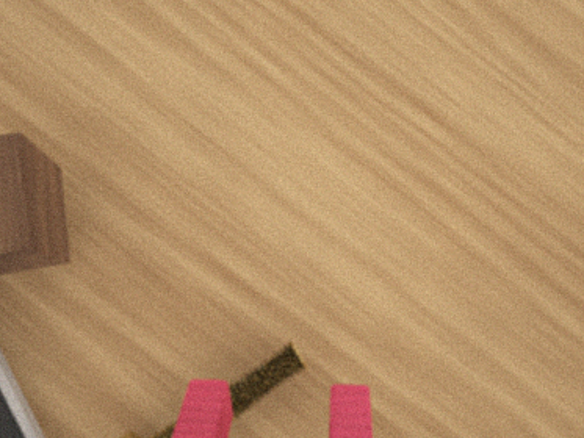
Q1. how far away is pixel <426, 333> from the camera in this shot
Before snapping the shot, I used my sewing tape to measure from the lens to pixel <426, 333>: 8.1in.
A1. 8.1in

